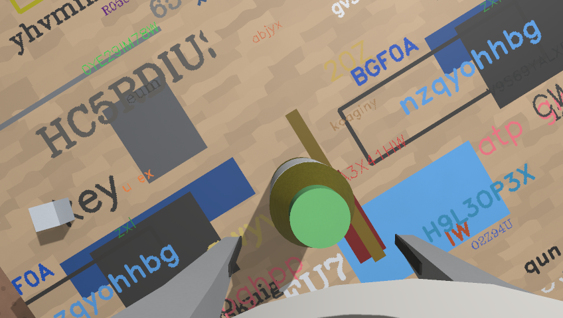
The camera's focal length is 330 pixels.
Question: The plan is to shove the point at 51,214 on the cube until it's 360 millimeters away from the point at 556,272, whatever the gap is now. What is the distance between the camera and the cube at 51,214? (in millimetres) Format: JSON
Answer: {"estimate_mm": 244}

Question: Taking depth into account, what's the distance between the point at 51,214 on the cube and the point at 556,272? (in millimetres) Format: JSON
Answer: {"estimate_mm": 408}

